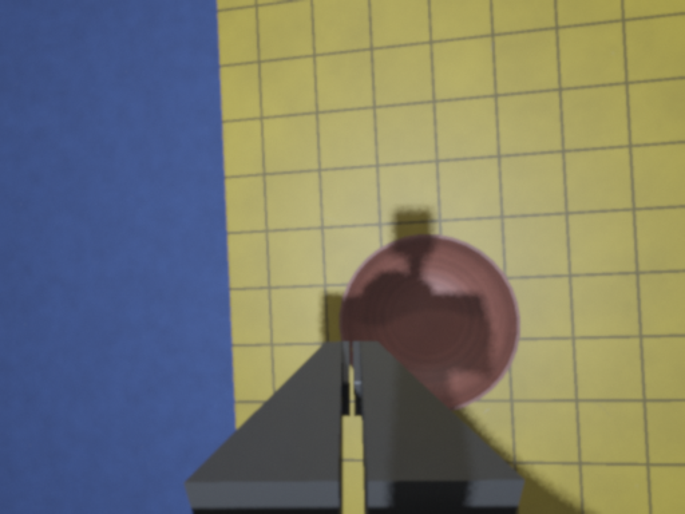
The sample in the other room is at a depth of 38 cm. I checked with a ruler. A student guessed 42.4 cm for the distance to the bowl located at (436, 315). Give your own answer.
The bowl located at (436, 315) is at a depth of 46.7 cm.
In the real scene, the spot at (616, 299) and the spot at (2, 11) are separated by 189 cm, point to point.
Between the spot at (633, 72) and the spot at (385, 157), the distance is 23.8 cm.
